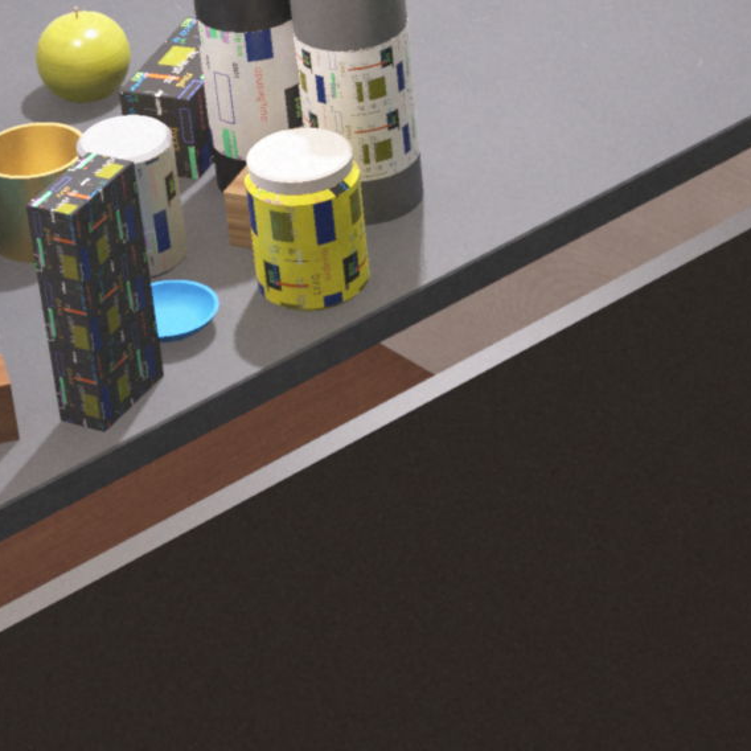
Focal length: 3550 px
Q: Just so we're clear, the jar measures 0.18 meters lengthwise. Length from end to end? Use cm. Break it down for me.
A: Real size = 18.0 cm (as stated)
There's nothing to calculate: the length is 18.0 cm.
